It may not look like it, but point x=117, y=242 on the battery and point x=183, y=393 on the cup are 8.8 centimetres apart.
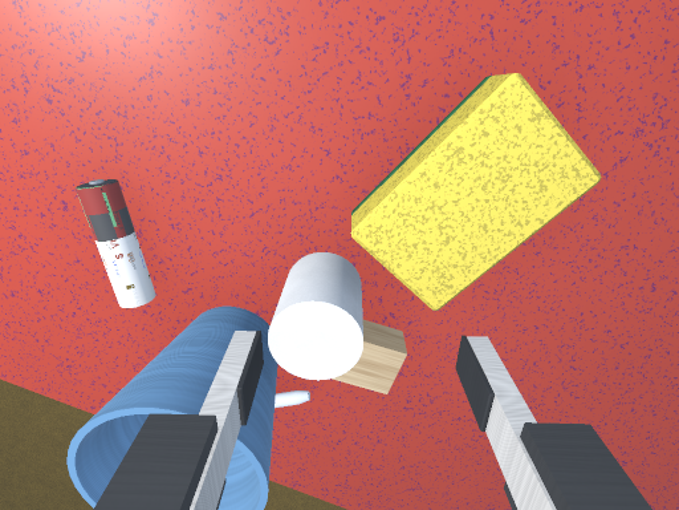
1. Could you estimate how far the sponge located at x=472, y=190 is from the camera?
About 15 centimetres
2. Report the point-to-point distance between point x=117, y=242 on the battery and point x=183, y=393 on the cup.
8.8 centimetres
